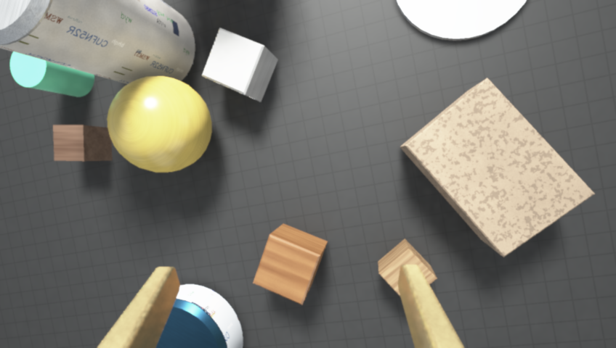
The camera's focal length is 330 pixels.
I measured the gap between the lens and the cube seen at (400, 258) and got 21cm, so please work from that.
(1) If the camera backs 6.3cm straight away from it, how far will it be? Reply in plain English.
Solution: That comes to 27.3cm.
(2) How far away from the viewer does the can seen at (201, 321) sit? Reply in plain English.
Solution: The scene depth at the can seen at (201, 321) is 23cm.
